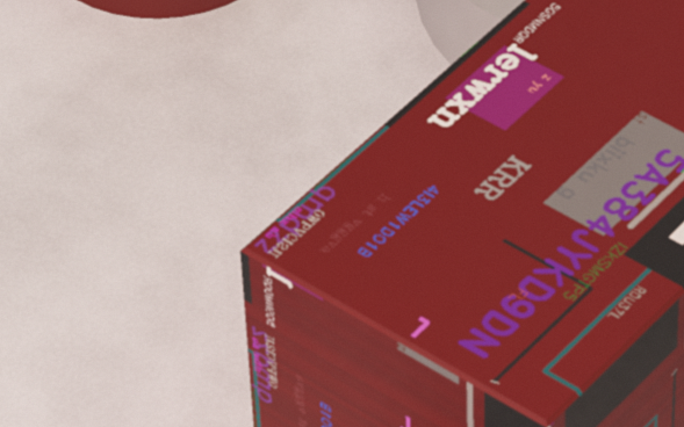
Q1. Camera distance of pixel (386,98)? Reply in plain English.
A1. The range from the camera to pixel (386,98) is 851 mm.

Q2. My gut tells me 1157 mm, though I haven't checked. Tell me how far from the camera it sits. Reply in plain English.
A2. The camera sees pixel (386,98) at a depth of 851 mm.

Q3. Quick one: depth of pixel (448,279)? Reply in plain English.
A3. In camera coordinates, pixel (448,279) has a depth of 703 mm.

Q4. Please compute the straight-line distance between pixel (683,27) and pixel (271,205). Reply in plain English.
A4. In the real scene, pixel (683,27) and pixel (271,205) are separated by 119 mm, point to point.

